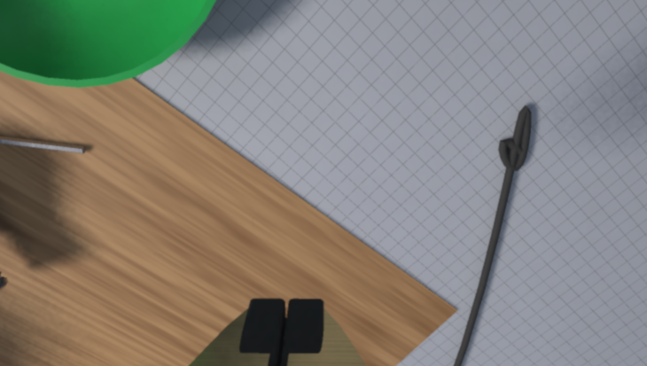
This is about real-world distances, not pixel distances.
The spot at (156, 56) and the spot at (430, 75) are 123mm apart.
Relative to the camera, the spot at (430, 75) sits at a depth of 201mm.
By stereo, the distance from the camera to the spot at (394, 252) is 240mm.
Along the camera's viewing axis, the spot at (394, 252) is 240mm out.
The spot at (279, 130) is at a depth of 211mm.
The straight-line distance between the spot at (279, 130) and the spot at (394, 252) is 97mm.
